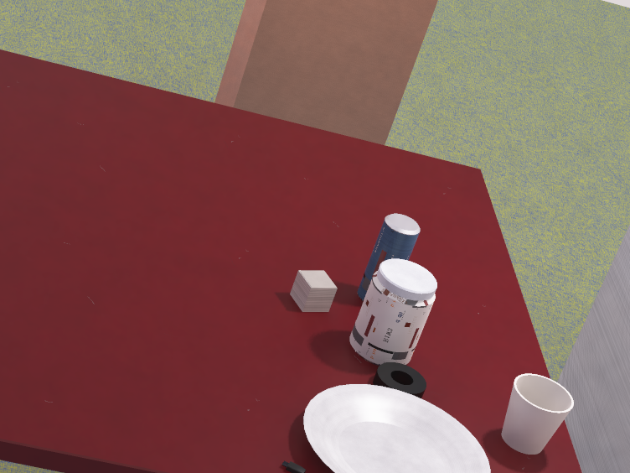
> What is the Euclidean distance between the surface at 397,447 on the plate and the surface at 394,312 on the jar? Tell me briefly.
Roughly 20 cm.
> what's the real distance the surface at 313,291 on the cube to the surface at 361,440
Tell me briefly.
Around 29 cm, point to point.
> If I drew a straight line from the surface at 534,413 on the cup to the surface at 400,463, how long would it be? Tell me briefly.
That's roughly 20 cm.
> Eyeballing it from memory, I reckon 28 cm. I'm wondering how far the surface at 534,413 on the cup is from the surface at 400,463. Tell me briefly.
approx 20 cm
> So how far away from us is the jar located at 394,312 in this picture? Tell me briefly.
Approximately 220 cm.
